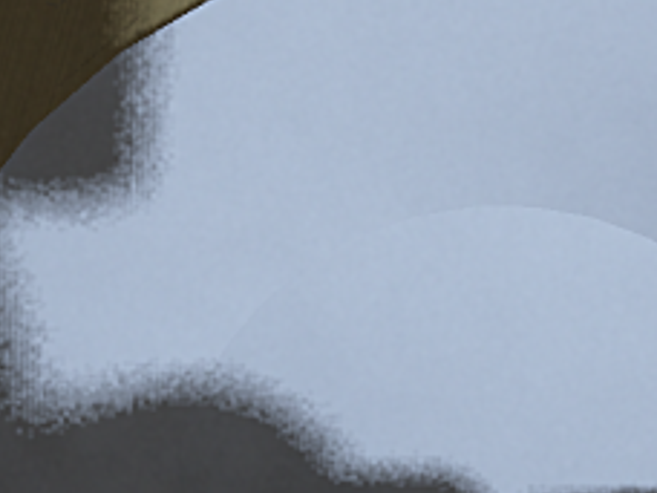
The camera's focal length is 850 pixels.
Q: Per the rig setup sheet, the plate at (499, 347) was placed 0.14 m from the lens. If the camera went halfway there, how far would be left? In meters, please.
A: 0.07 m
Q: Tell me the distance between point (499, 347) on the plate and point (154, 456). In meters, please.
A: 0.06 m
